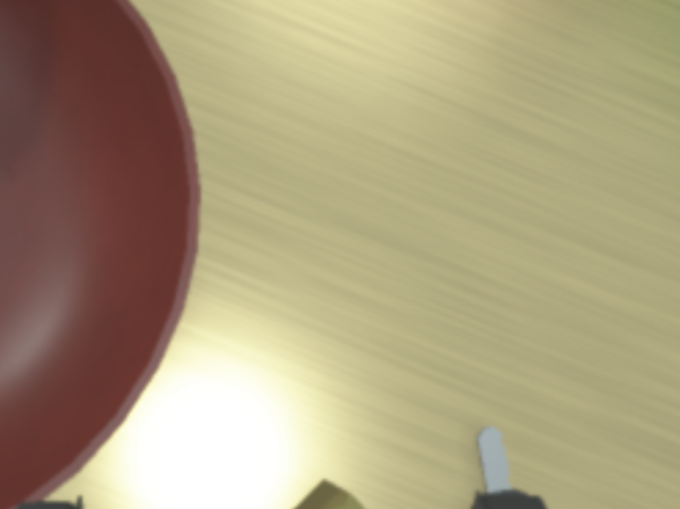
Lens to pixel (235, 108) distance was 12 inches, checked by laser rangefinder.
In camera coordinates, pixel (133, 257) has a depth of 11 inches.
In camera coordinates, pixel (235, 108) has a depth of 12 inches.
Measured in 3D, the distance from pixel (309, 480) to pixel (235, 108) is 4 inches.
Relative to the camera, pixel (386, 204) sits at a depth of 12 inches.
